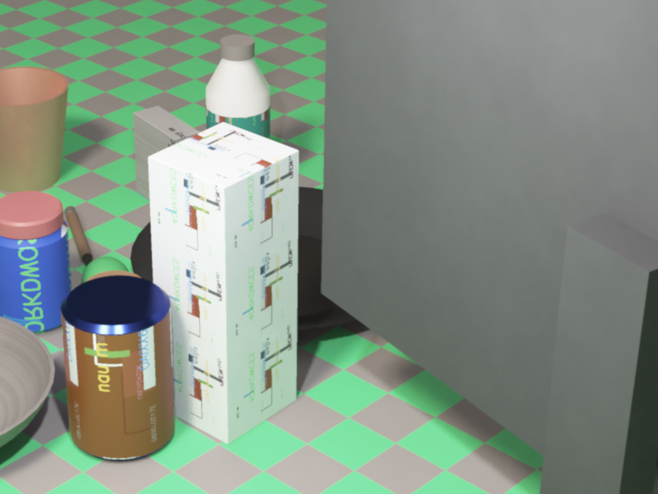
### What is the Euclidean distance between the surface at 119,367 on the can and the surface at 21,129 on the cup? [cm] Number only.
41.6

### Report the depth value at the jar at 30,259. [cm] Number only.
119

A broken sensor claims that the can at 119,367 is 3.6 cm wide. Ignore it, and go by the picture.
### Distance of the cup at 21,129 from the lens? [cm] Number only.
139.9

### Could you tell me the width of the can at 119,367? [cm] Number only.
7.2

